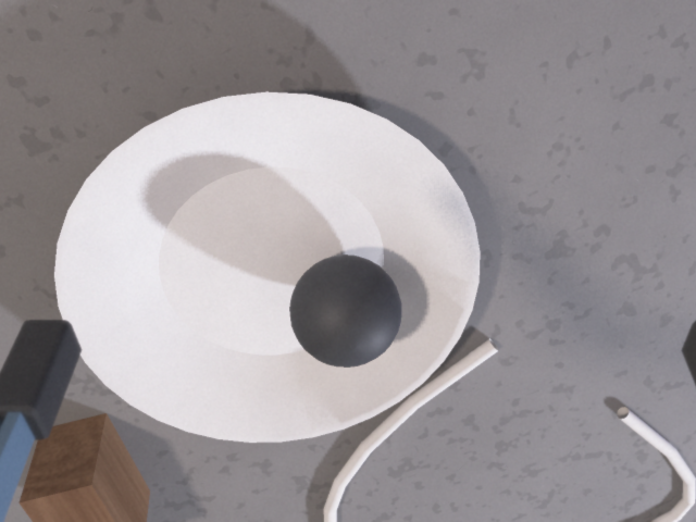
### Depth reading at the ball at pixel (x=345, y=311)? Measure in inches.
10.2 in

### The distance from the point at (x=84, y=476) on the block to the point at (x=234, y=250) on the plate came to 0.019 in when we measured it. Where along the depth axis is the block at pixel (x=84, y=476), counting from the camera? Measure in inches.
11.8 in

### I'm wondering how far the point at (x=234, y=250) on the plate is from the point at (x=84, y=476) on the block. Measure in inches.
Roughly 4.4 in. The 0.019 in figure must have the wrong number or unit.

